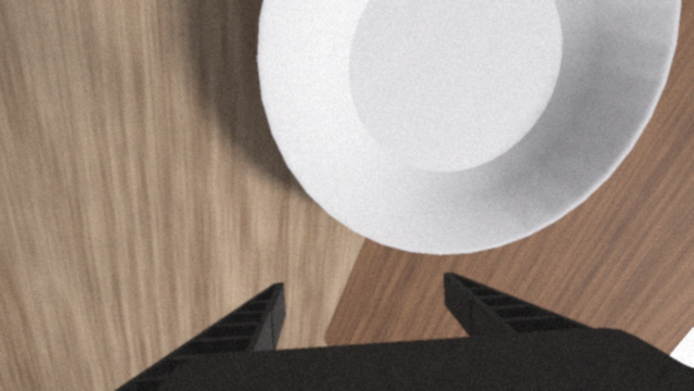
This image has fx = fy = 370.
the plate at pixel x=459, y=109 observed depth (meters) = 0.2
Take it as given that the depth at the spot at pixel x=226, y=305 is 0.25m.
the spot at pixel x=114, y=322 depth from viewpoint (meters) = 0.25
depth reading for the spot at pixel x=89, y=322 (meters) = 0.25
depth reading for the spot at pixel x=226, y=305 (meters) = 0.25
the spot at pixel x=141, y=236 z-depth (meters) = 0.23
